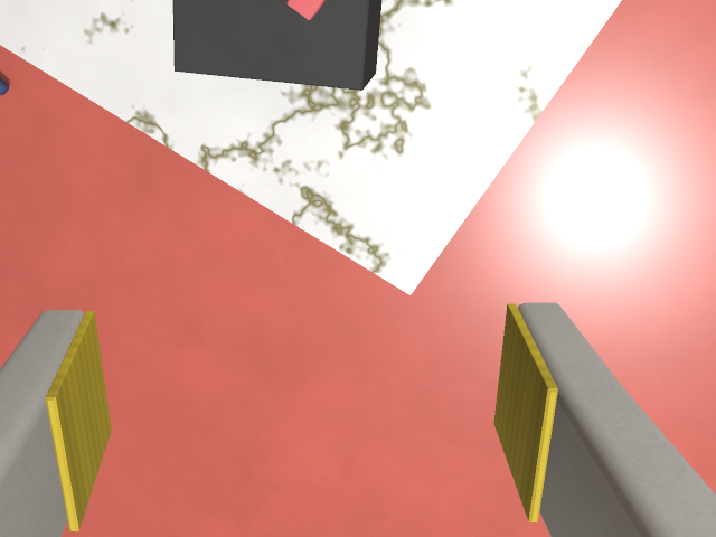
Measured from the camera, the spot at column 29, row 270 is 54 centimeters away.
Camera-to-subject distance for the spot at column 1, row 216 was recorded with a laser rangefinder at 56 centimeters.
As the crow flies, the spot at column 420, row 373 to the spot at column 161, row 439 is 21 centimeters.
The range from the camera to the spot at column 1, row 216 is 56 centimeters.
